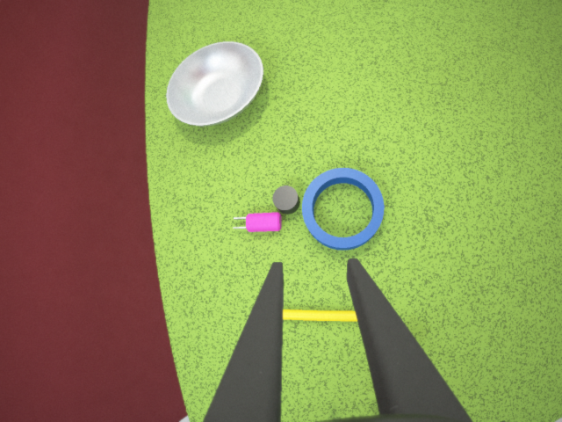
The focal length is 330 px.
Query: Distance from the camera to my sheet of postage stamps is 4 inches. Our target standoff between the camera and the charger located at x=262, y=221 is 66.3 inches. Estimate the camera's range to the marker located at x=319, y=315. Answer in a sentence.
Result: I'd say 14.8 inches.
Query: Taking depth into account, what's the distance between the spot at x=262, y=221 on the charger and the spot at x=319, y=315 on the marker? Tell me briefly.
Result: Roughly 5.3 inches.
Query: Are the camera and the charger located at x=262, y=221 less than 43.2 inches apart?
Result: yes
